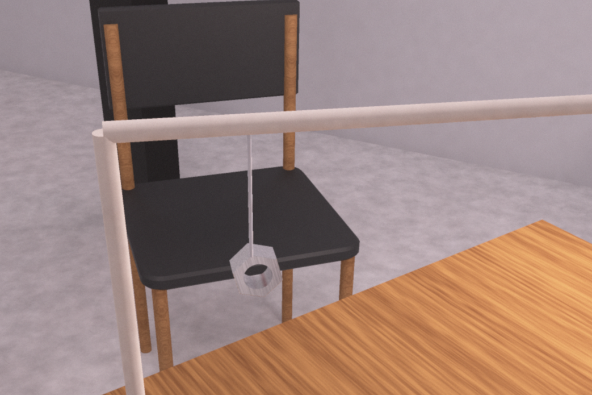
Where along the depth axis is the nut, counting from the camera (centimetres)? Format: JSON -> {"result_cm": 42.3}
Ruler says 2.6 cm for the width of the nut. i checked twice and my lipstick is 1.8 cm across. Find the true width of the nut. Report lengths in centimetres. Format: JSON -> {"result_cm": 2.6}
